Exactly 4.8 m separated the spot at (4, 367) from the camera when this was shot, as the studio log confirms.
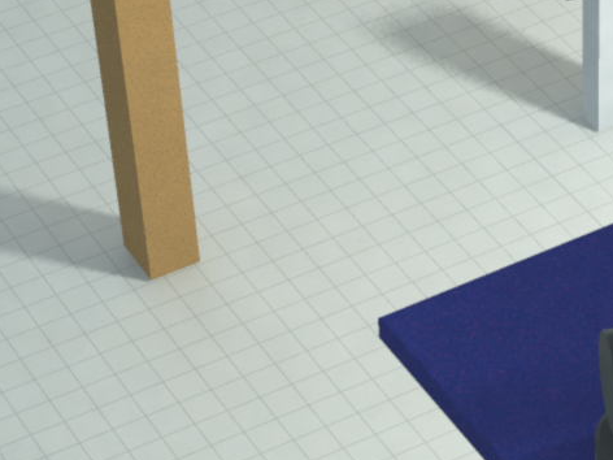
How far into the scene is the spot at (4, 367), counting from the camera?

4.8 m

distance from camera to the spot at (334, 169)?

~5.16 m

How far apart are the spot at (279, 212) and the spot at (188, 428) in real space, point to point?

~0.57 m

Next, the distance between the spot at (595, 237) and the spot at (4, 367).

~1.71 m

